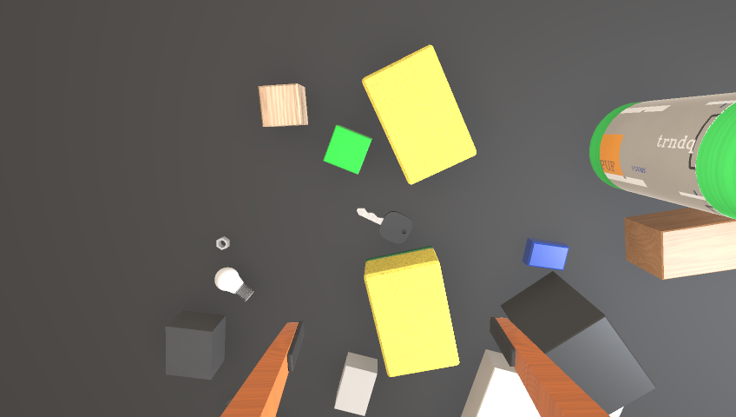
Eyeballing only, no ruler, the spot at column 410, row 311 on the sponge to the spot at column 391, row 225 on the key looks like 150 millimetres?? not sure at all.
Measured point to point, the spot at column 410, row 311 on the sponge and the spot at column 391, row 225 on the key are 72 millimetres apart.
